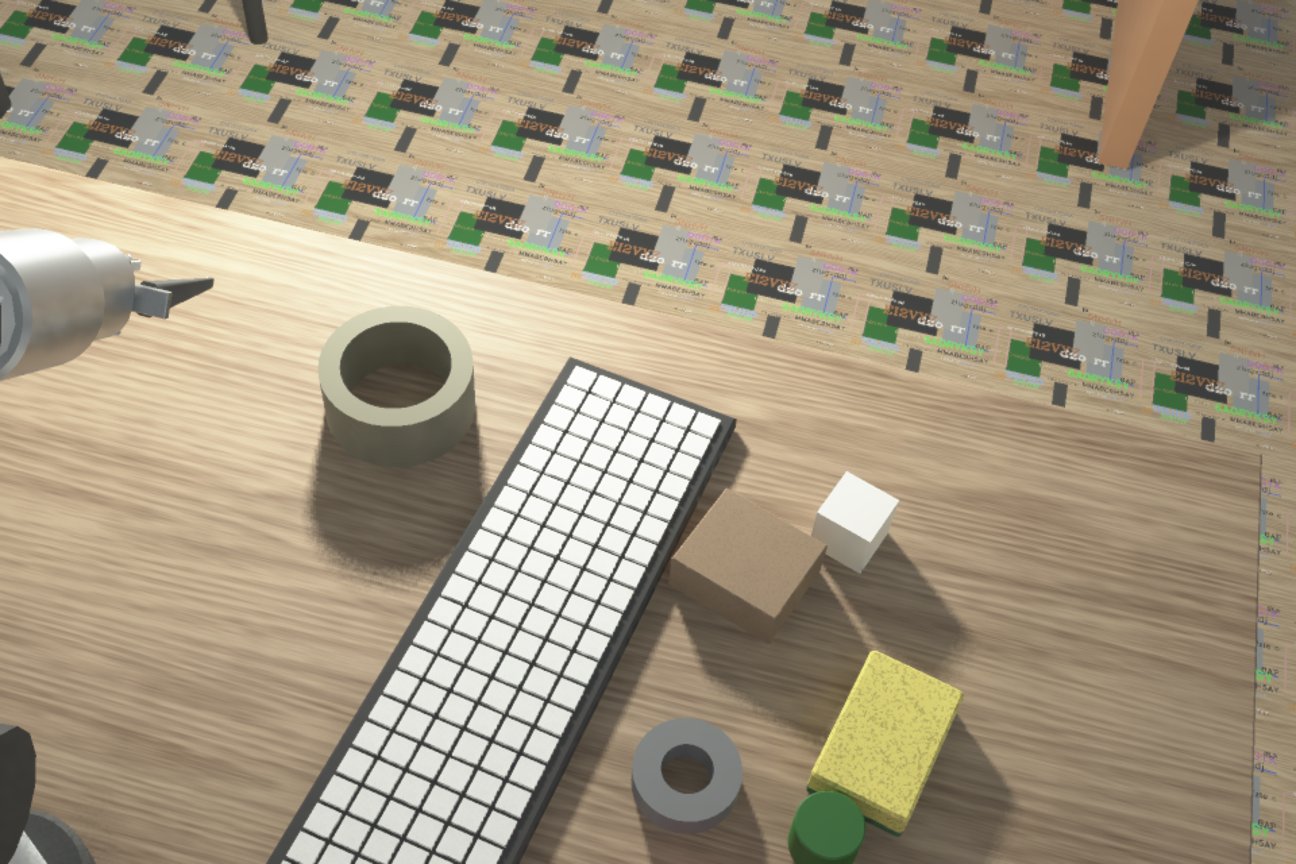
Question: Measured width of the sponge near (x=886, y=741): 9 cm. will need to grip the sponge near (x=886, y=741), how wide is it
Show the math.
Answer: Actual size = 9.0 cm (from the question)
Answer: 9.0 cm
